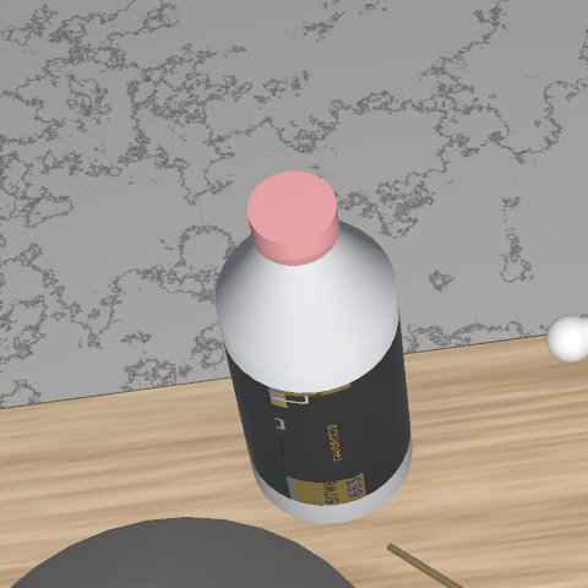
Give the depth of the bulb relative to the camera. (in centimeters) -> 85.5 centimetres
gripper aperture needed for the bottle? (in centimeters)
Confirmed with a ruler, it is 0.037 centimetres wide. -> Roughly 6.2 centimetres. The 0.037 centimetres figure must have the wrong number or unit.
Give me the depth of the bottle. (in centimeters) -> 73.4 centimetres
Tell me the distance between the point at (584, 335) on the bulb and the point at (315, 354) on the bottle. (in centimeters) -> 15.8 centimetres
